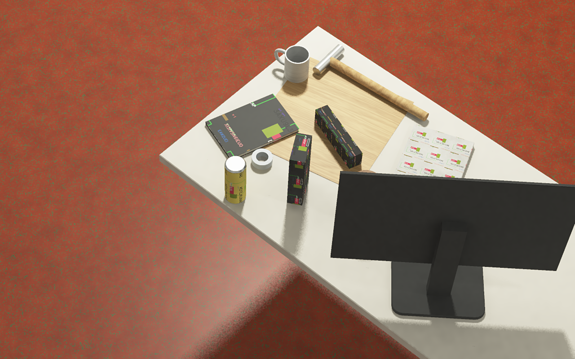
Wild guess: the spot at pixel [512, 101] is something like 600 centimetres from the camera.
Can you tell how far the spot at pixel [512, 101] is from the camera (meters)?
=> roughly 4.2 meters
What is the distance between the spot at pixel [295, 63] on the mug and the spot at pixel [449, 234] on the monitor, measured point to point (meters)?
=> roughly 0.77 meters
